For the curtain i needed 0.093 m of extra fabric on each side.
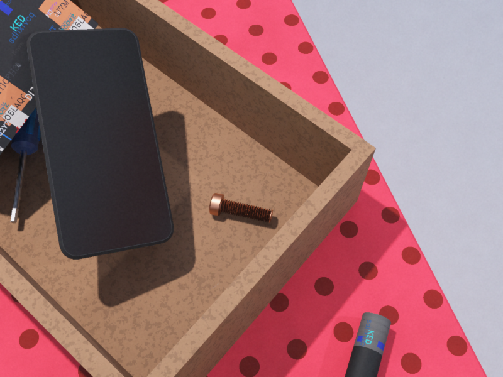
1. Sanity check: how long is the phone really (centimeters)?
14.2 cm
